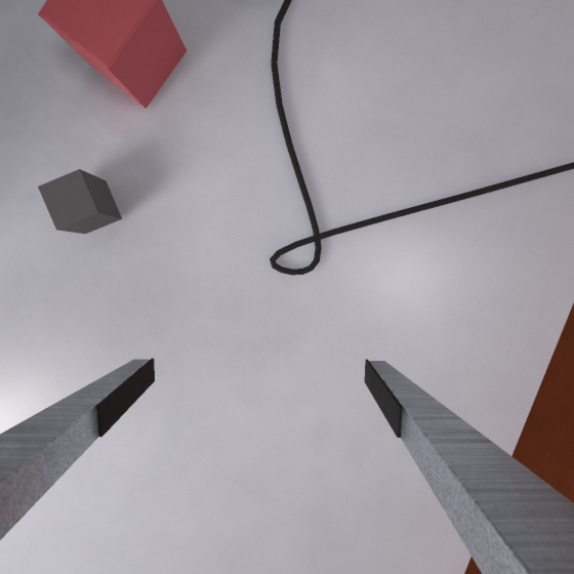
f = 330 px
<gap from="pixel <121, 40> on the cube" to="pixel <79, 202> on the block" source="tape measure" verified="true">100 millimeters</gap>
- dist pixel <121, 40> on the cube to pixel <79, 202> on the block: 100 millimeters
